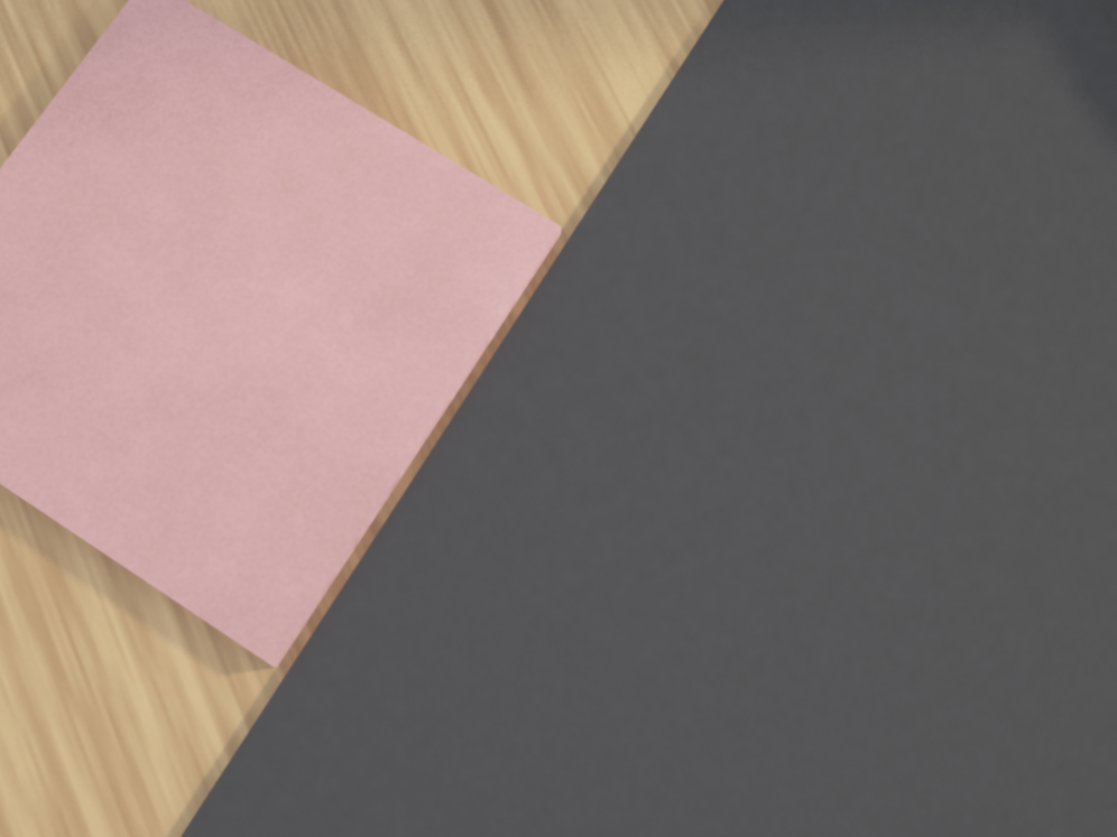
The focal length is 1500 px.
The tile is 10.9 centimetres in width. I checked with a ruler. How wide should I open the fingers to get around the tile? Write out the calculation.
Actual size = 10.9 cm (given)
Answer: 10.9 cm
